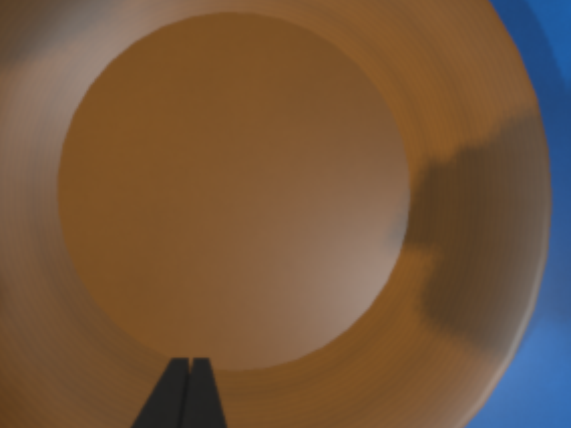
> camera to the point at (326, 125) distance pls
About 21.2cm.
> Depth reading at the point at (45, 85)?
I'd say 18.5cm.
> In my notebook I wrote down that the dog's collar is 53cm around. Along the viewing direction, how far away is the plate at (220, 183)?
About 20.3cm from the camera.
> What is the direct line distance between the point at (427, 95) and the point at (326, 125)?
That's roughly 3.6cm.
